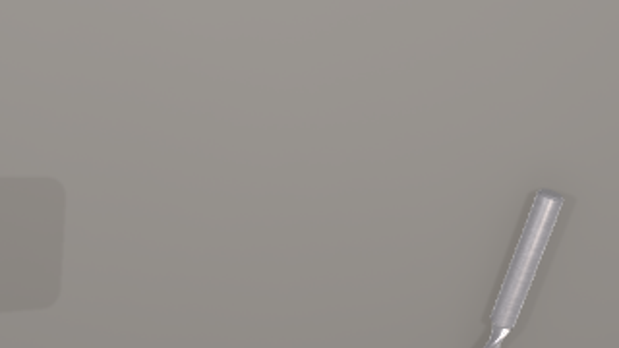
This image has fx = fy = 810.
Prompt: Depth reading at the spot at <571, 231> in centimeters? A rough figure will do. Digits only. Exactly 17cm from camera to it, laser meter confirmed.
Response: 17

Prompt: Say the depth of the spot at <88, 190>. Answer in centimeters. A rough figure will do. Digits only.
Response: 17

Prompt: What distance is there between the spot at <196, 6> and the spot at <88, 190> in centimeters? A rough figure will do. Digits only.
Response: 5

